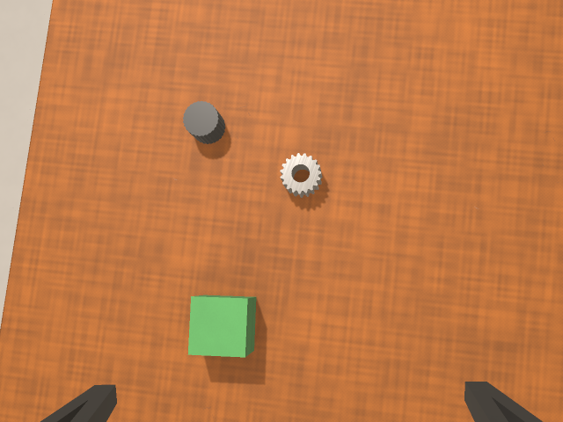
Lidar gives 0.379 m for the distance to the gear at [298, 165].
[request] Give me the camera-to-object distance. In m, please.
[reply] Depth: 0.379 m.
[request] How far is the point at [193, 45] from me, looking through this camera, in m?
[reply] That's 0.411 m.
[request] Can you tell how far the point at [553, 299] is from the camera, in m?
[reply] 0.366 m from the camera.
